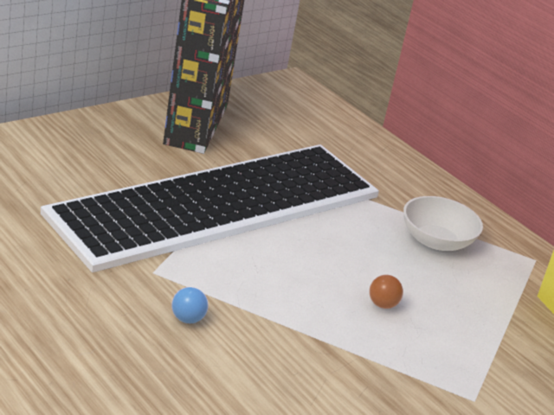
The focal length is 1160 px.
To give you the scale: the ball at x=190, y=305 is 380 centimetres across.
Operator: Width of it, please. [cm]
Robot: About 4 centimetres, going by the photo. Is 380 centimetres a typo?
